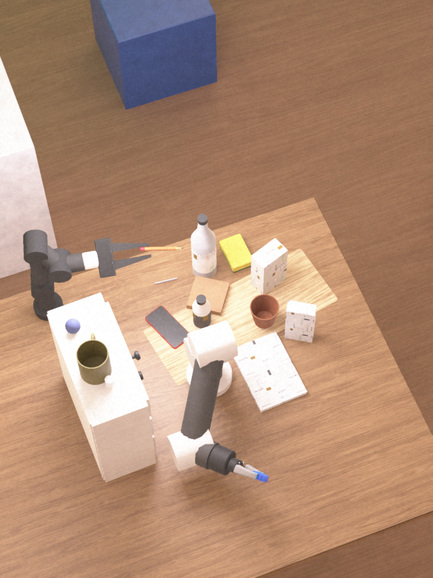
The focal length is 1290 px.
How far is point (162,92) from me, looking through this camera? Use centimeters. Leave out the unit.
549
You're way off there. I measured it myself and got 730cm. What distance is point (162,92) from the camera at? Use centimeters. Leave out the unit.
730
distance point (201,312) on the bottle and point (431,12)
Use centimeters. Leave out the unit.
329
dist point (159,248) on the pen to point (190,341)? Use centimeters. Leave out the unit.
44
